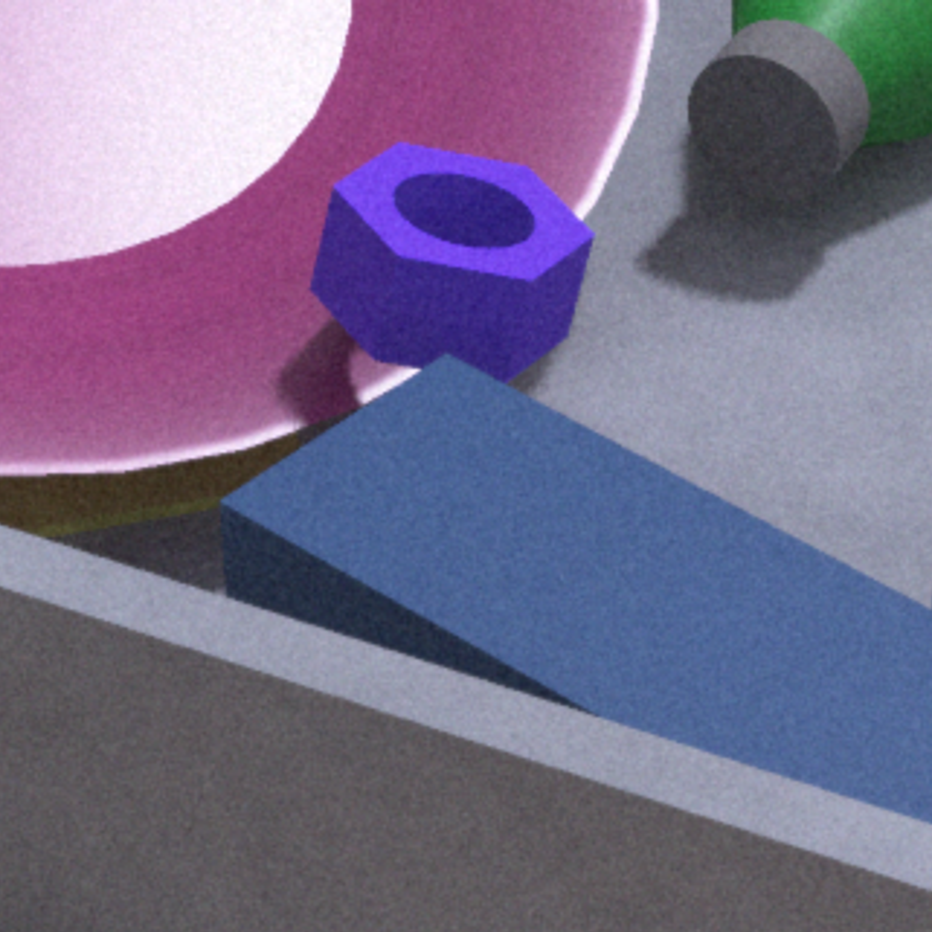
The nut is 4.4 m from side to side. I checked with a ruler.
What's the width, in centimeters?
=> It looks closer to 4.4cm, so I'd double-check that 4.4 m.
